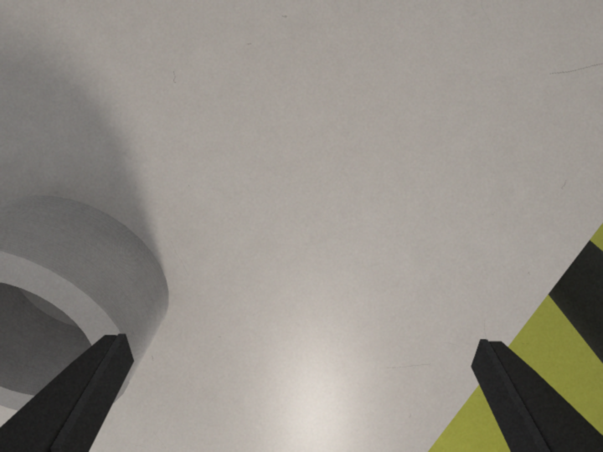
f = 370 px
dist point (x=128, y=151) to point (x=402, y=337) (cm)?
18.1

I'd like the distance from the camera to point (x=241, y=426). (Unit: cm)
27.6

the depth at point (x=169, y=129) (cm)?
16.9

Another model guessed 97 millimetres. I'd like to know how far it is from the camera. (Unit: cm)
16.9

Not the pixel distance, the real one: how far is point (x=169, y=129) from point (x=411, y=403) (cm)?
22.6

